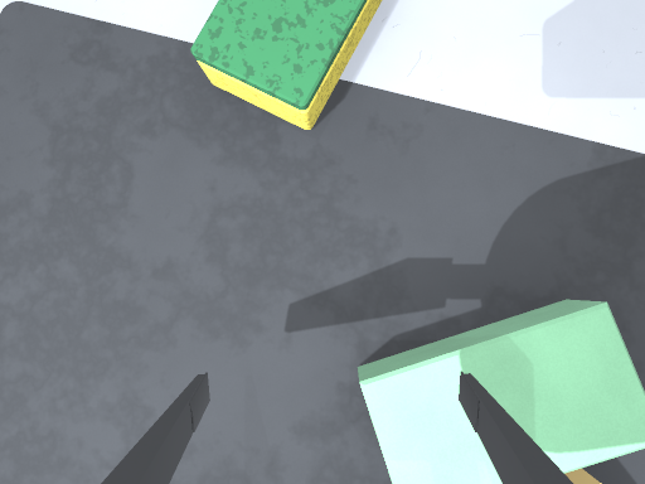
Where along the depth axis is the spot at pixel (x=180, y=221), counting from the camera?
191 millimetres.
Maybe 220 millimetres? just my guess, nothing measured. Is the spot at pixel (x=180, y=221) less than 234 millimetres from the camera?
Yes.
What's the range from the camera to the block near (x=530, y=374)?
144 millimetres.
